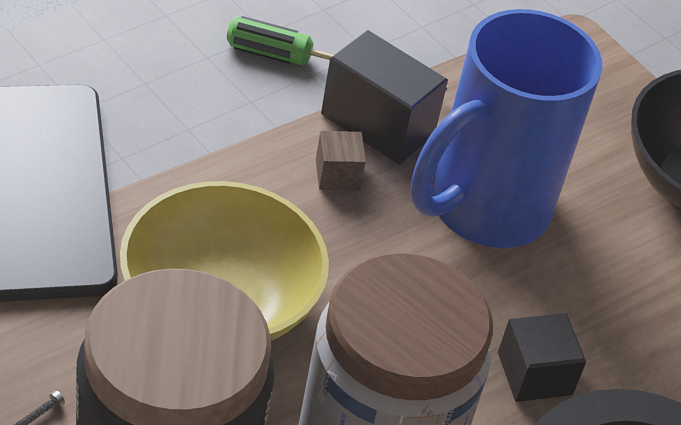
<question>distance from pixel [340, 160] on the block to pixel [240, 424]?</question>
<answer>approx. 9.5 inches</answer>
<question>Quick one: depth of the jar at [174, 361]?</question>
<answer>approx. 22.5 inches</answer>
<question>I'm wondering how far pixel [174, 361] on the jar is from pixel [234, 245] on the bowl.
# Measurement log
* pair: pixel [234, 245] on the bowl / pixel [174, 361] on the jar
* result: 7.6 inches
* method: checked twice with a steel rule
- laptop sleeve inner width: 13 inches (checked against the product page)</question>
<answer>7.6 inches</answer>
